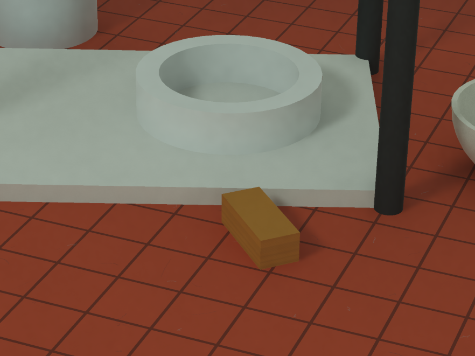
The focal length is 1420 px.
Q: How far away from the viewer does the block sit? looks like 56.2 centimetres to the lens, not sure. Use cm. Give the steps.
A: Actual size ≈ 2.5 cm
Edge pixels: (239, 244), (280, 211)
Size in pixels = √((280 − 239)² + (244 − 211)²) = 53 px
Depth = focal length × actual size / size in pixels = 1420 × 2.5 / 53 = 67.0 cm
